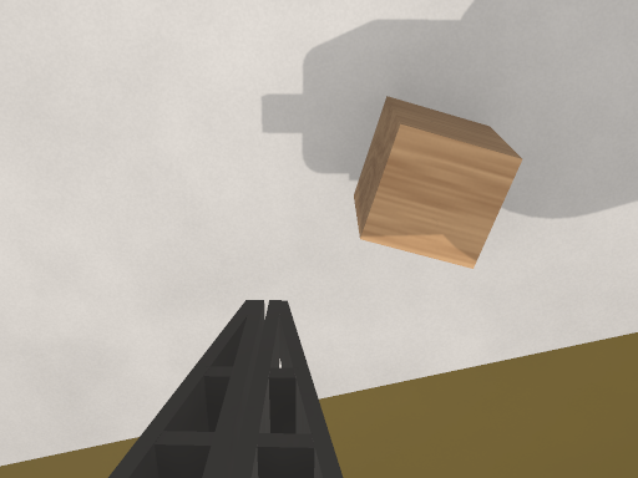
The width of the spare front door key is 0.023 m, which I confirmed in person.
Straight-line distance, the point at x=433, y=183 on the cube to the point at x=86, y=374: 0.123 m.
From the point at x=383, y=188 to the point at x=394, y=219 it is 0.008 m.
